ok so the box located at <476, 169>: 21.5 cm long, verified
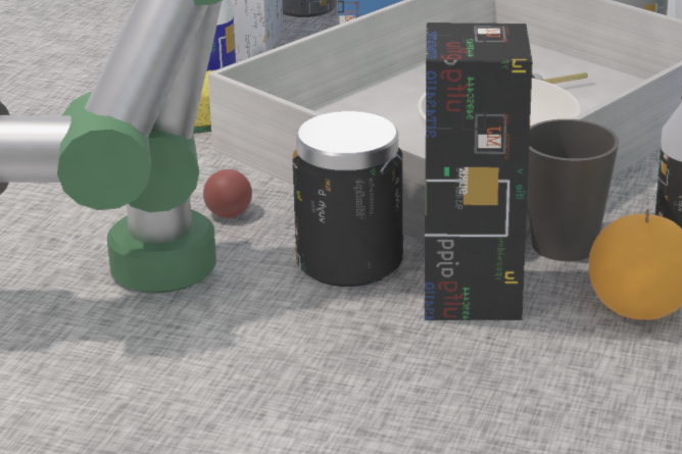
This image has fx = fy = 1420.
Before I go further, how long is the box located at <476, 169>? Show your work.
True size = 21.5 cm (your figure)
No estimate is needed, so the answer is 21.5 cm.
